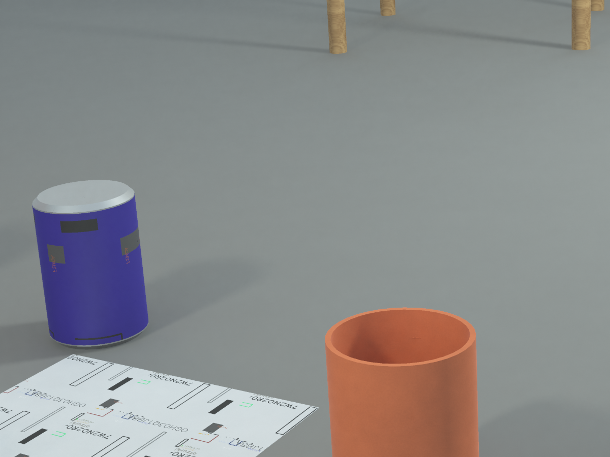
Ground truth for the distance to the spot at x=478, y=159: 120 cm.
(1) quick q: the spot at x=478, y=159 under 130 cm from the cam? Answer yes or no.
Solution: yes
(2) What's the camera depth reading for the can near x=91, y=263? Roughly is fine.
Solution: 80 cm
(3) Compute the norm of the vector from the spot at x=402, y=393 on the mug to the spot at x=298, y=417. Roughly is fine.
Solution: 17 cm
